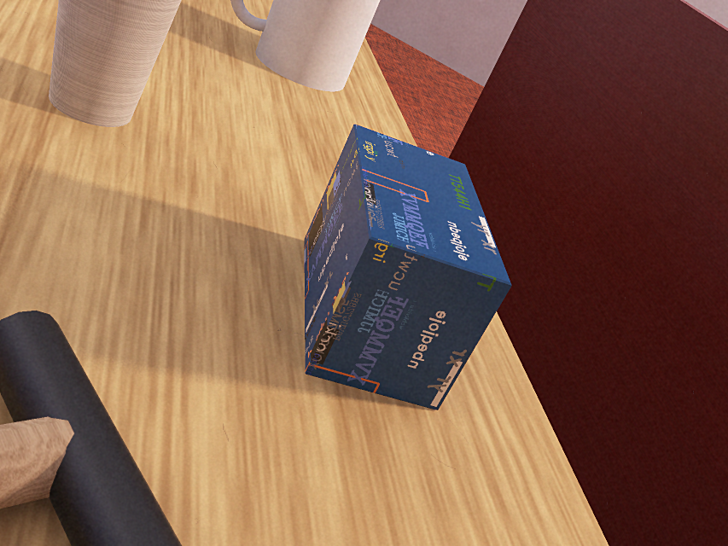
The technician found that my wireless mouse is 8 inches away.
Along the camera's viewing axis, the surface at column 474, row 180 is 54.2 inches out.
